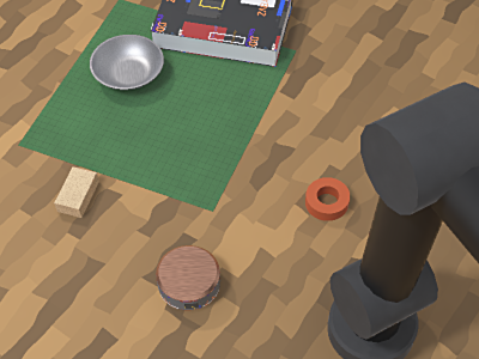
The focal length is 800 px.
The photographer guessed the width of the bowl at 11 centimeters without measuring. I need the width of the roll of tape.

6.1 centimeters

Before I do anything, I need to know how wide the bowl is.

11.3 centimeters

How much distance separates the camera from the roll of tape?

112.6 centimeters

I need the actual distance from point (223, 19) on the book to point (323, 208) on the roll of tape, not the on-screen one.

38.3 centimeters

